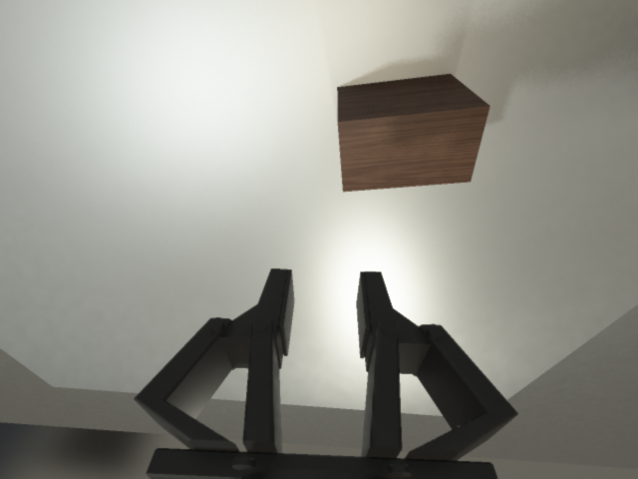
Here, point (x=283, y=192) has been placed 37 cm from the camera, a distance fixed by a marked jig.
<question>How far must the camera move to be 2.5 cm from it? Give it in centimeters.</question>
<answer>34.5 cm</answer>
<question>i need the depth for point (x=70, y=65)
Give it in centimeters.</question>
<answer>28.3 cm</answer>
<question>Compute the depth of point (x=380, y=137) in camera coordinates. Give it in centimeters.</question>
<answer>22.1 cm</answer>
